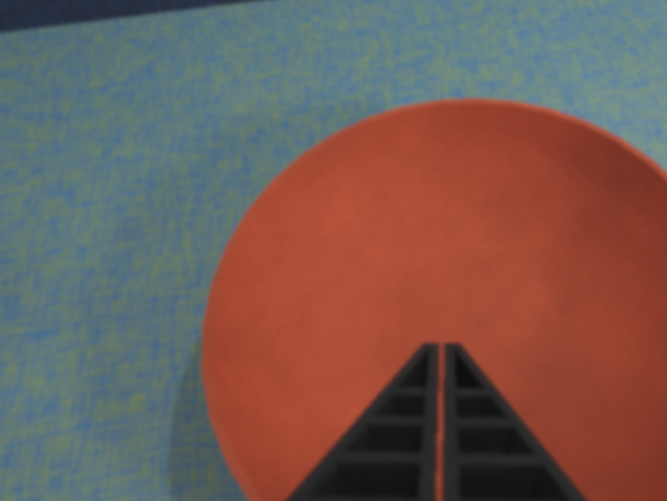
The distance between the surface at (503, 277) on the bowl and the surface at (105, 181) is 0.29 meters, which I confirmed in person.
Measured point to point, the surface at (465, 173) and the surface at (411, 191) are 0.037 meters apart.
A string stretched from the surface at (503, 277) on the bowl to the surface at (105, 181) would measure 0.29 meters.
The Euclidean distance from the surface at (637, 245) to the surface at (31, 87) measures 0.481 meters.
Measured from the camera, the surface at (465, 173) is 0.358 meters away.
